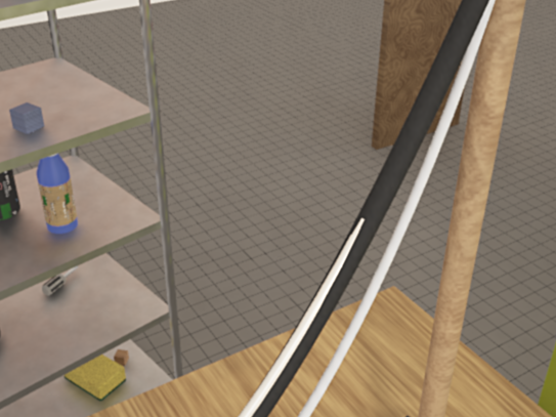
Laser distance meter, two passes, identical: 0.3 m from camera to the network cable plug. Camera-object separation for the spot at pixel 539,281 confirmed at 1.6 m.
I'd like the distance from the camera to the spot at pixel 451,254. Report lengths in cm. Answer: roughly 31.2 cm
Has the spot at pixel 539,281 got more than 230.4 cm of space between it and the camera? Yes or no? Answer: no
